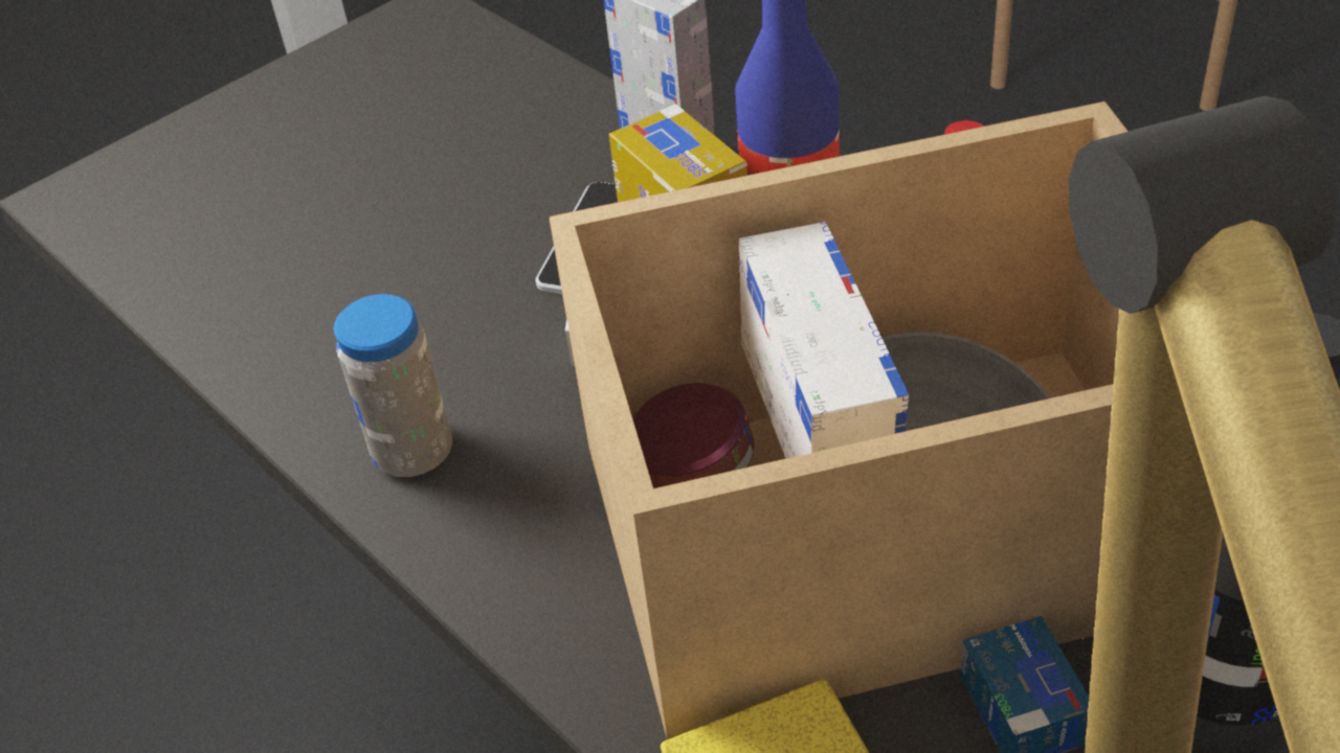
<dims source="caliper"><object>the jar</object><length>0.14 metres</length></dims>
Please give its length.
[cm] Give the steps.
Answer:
Real span ≈ 14.0 cm (given)
There's nothing to calculate: the length is 14.0 cm.
